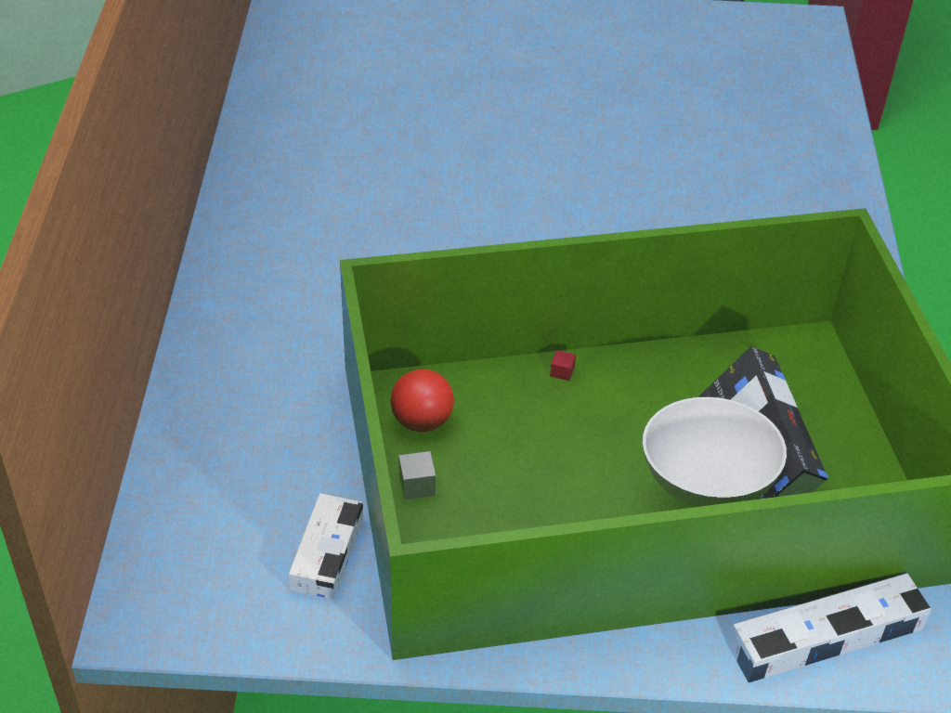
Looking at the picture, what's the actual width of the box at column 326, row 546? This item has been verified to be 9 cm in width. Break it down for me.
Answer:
Actual size = 9.0 cm (as stated)
So the width is 9.0 cm.
